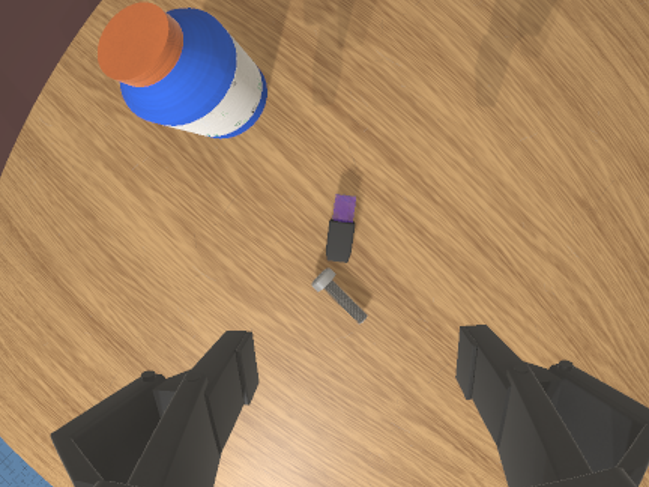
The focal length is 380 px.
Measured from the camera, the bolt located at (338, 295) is 9 inches away.
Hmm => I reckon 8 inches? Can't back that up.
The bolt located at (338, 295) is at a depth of 9 inches.
